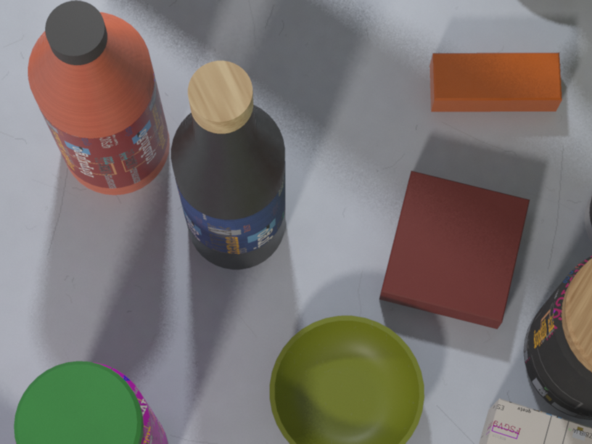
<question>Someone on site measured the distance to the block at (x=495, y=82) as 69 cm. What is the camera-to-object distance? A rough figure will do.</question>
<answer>69 cm</answer>
